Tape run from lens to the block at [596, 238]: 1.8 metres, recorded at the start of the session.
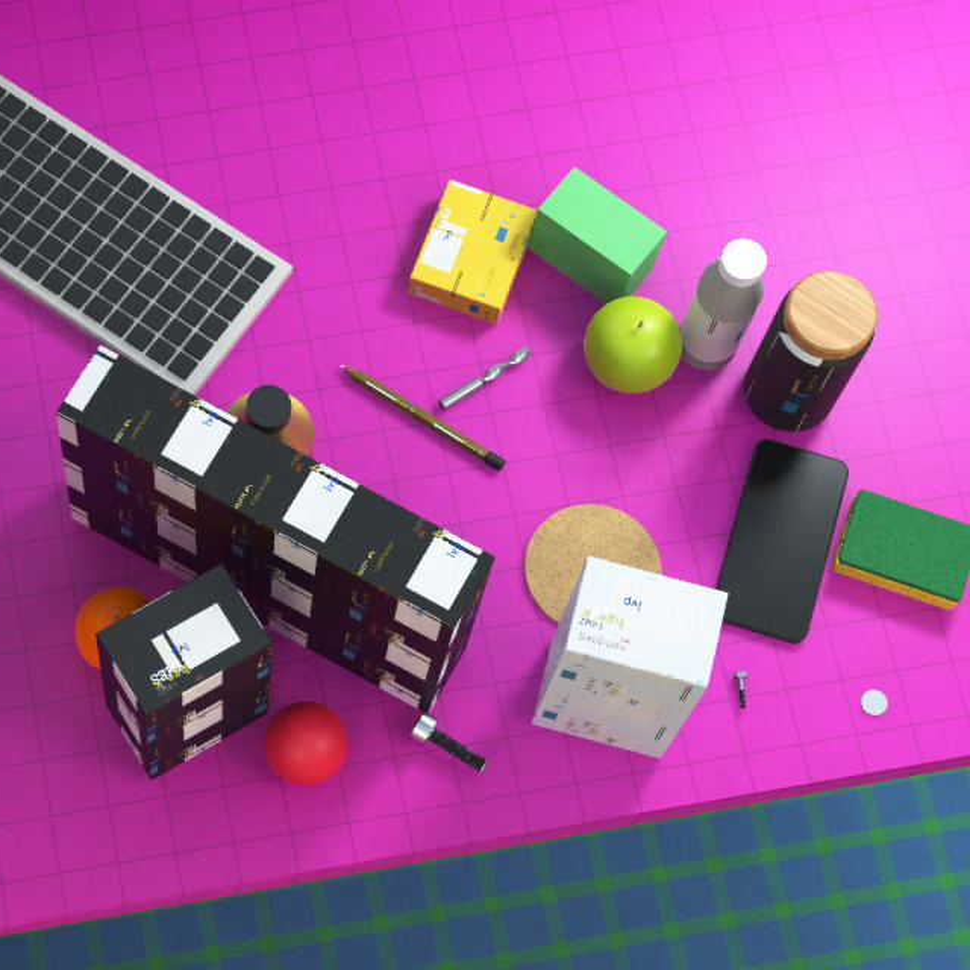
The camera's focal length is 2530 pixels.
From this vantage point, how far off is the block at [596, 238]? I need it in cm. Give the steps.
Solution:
Distance from the camera: about 180.0 cm (from the question)
Answer: 180.0 cm
